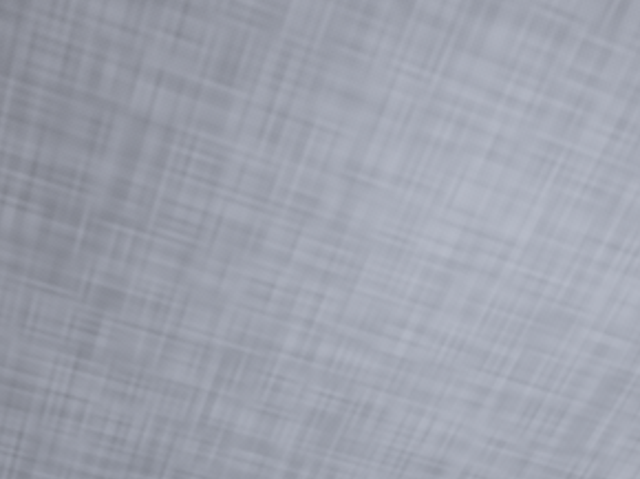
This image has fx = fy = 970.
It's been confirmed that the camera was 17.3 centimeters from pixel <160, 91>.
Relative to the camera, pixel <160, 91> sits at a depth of 17.3 centimeters.
